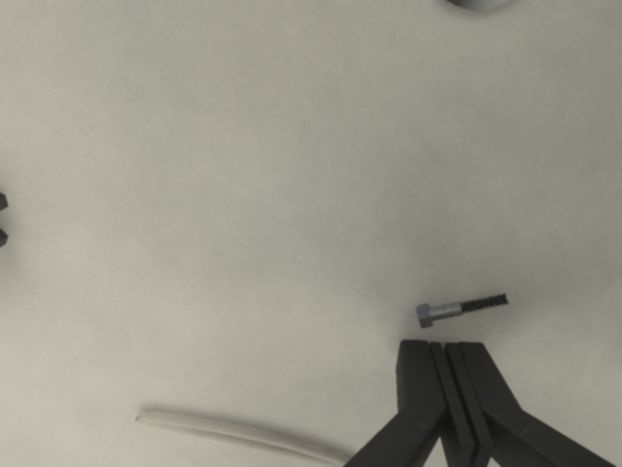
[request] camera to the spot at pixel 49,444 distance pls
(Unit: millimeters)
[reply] approximately 150 mm
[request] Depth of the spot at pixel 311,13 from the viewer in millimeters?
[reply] approximately 72 mm
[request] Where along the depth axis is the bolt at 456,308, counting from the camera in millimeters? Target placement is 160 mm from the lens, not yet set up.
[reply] approximately 92 mm
